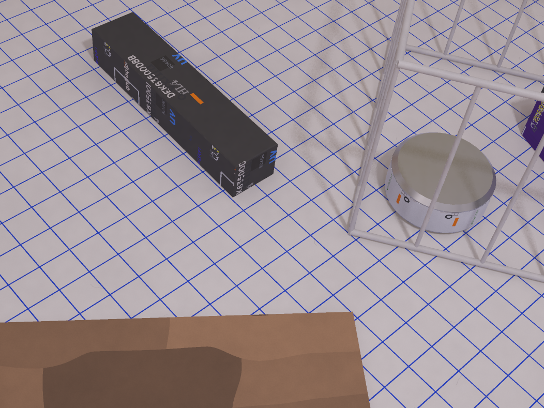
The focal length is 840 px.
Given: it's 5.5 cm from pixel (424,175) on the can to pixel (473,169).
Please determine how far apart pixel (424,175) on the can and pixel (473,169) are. 5.5 cm
